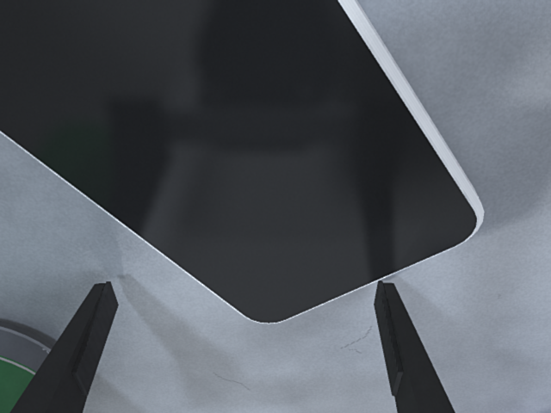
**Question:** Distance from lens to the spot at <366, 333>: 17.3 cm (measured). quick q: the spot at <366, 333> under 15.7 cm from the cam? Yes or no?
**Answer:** no

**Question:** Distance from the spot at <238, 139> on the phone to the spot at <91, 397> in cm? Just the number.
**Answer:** 16.2

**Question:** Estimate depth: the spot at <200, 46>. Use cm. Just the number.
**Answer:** 9.3

